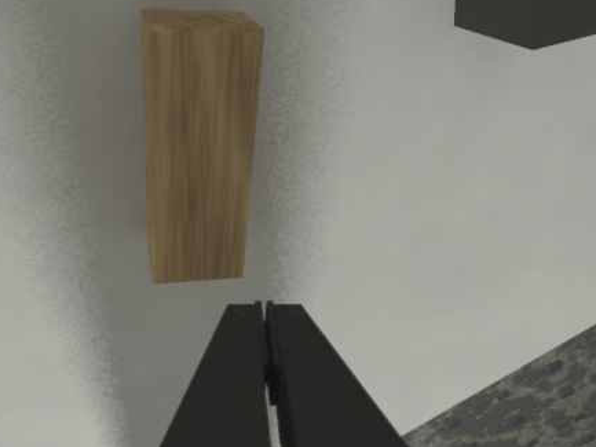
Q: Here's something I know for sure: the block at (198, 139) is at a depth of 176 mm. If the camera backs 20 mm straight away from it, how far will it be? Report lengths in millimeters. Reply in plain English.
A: That comes to 196 mm.
